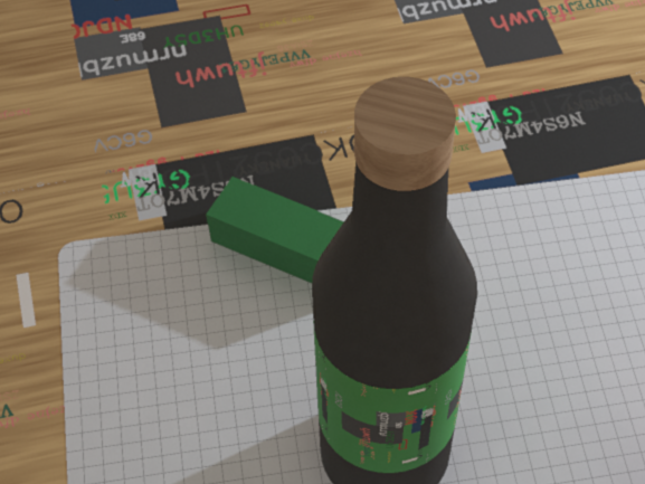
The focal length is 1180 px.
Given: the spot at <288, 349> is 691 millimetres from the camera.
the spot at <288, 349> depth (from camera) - 691 millimetres.
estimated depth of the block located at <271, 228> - 706 millimetres.
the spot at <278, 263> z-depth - 717 millimetres.
